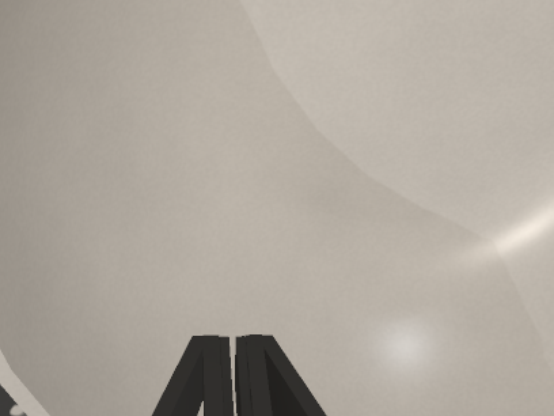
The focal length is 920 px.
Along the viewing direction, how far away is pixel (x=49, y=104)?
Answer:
about 137 mm
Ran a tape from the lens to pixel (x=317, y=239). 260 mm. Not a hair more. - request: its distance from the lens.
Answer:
260 mm
